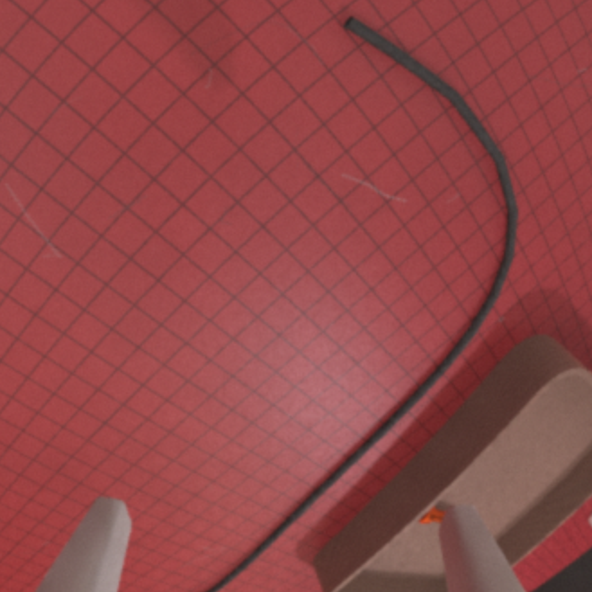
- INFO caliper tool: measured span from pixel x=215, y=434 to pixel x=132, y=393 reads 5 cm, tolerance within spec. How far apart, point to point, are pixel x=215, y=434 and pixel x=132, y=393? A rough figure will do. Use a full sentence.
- The distance from pixel x=215, y=434 to pixel x=132, y=393 is 5 cm.
